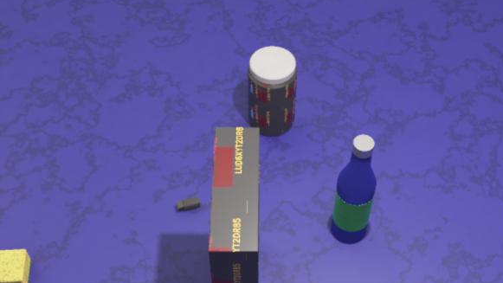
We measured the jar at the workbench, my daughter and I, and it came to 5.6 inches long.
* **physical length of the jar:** 5.6 inches
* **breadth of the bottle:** 2 inches
